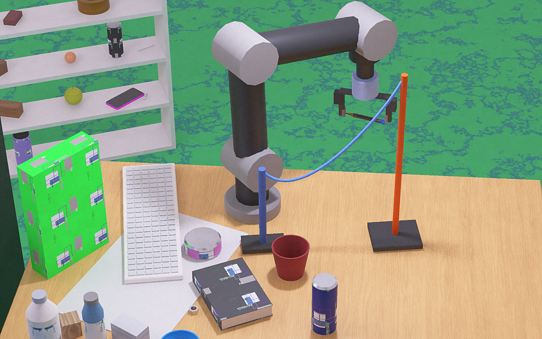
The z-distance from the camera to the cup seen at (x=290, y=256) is 2.8 m.
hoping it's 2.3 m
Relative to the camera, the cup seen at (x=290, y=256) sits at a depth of 2.8 m.
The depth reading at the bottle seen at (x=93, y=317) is 2.6 m.
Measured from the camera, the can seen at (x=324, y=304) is 2.6 m away.
